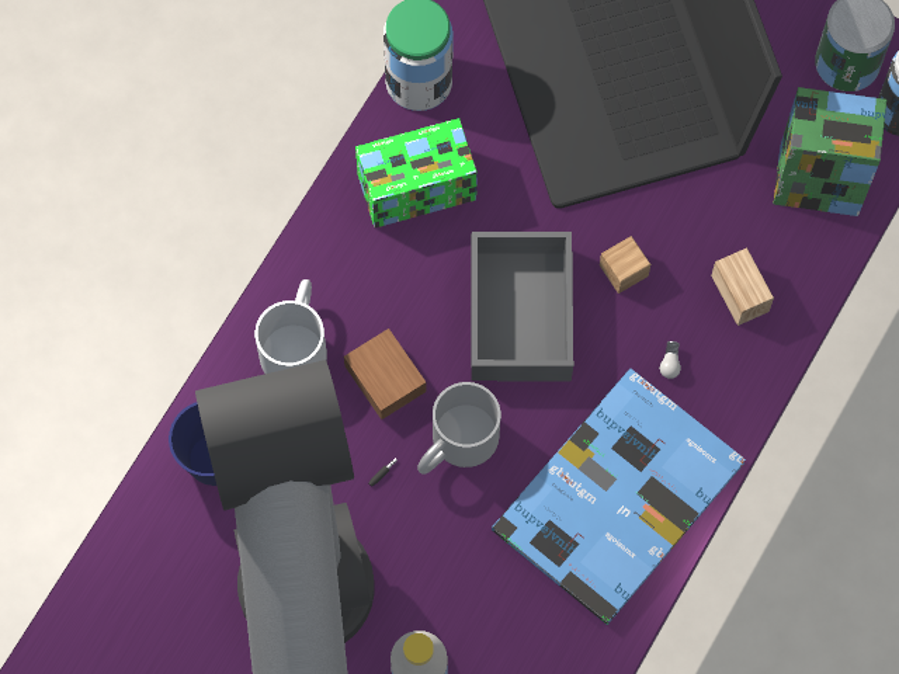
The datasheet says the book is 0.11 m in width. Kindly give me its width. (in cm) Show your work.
Actual span ≈ 11.0 cm (from the question)
Answer: 11.0 cm
